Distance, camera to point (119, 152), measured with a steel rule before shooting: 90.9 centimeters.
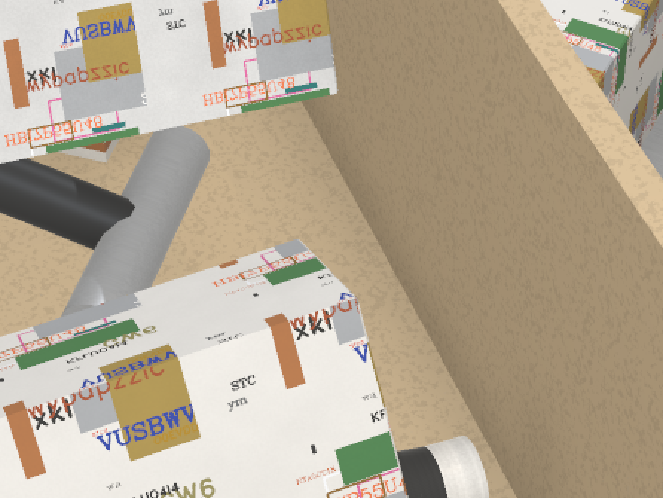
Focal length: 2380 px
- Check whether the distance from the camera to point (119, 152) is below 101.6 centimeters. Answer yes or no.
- yes
